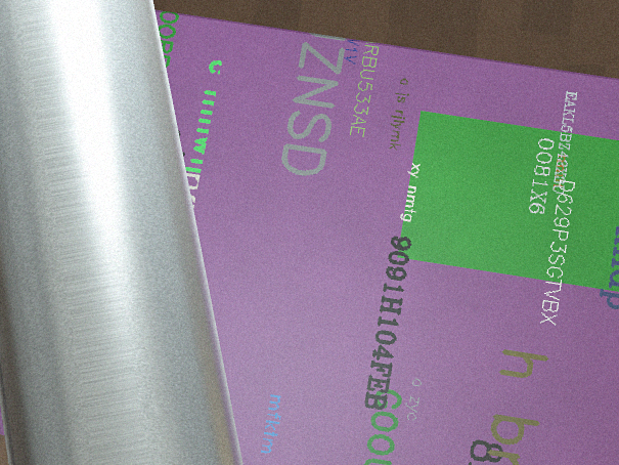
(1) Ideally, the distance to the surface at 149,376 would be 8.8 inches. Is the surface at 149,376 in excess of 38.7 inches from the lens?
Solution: No.
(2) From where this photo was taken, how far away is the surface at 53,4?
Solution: 35.3 inches.
